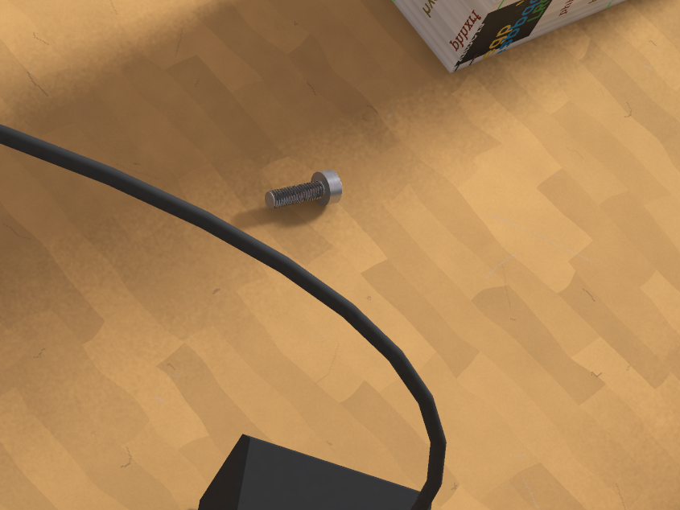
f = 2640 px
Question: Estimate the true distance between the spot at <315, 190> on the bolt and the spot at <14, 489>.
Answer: I'd say 0.156 m.

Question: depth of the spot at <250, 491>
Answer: I'd say 0.733 m.

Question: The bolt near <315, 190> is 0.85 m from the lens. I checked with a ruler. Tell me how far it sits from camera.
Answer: I'll go with the given 0.85 m.

